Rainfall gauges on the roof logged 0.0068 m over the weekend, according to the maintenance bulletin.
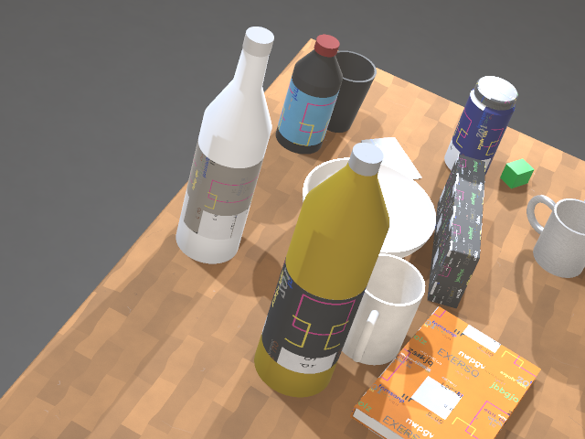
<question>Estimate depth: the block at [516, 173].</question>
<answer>About 1.69 m from the camera.</answer>
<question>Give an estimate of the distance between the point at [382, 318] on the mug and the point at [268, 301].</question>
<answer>I'd say 0.15 m.</answer>
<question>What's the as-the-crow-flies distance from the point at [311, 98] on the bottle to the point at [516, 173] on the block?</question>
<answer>Roughly 0.31 m.</answer>
